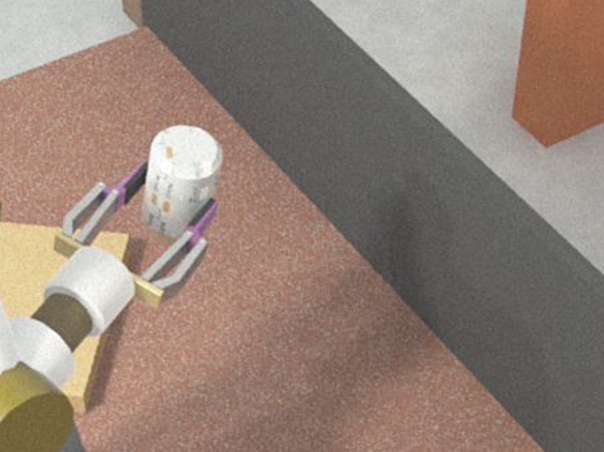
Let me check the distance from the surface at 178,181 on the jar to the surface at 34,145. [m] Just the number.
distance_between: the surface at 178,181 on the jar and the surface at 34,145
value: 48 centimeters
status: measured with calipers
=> 0.48
